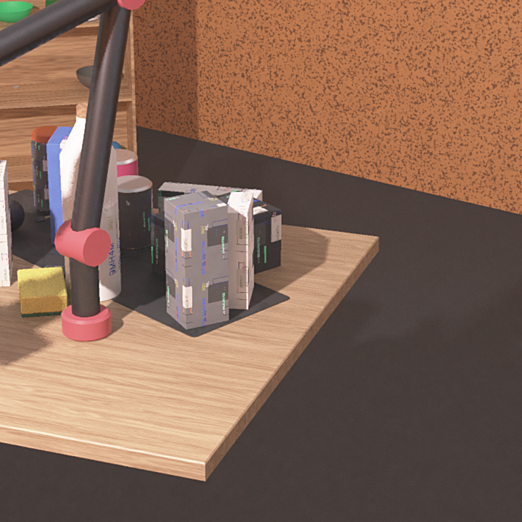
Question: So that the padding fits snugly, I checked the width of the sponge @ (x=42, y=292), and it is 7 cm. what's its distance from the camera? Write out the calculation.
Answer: Real size = 7.0 cm (as stated)
Edge pixels: (19, 293), (65, 290)
Apparent size = √((65 - 19)² + (293 - 290)²) = 46 px
Focal length ≈ 1780 px
Depth = focal length · real size / apparent size = 1780 · 7.0 / 46 = 270.9 cm
